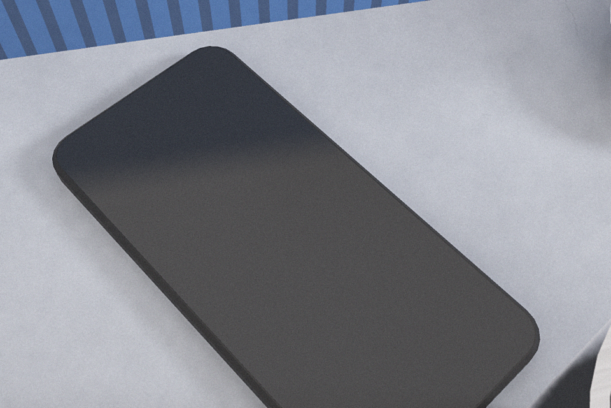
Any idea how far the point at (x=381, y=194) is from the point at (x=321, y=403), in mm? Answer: That's roughly 71 mm.
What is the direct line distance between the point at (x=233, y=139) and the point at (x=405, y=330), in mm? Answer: roughly 86 mm
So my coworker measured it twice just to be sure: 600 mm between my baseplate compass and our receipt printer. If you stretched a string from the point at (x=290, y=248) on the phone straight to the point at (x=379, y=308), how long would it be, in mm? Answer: Approximately 33 mm.
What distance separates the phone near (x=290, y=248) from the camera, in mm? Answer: I'd say 242 mm.
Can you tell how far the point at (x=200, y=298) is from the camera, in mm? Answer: That's 234 mm.
